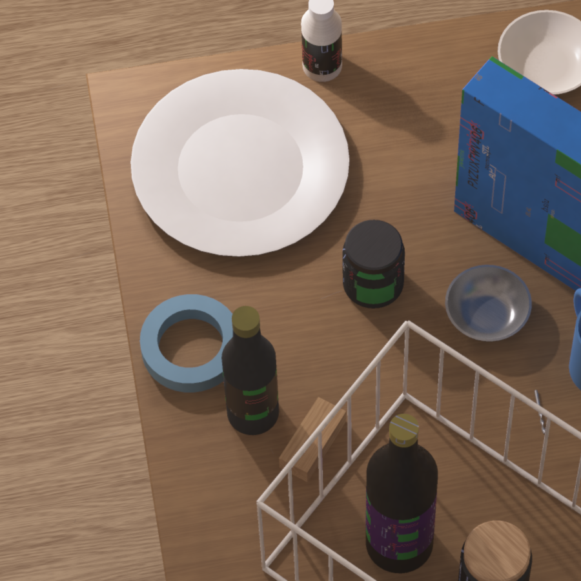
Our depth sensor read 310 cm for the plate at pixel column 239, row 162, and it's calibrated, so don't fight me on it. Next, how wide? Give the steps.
Distance from the camera = 310.0 cm (as stated)
Opposite edges: (131, 162), (348, 162)
Size in pixels = 348 - 131 = 217 px
Focal length: about 2580 px
Physical size = distance from the camera * size in pixels / focal length = 310.0 * 217 / 2580 = 26.1 cm
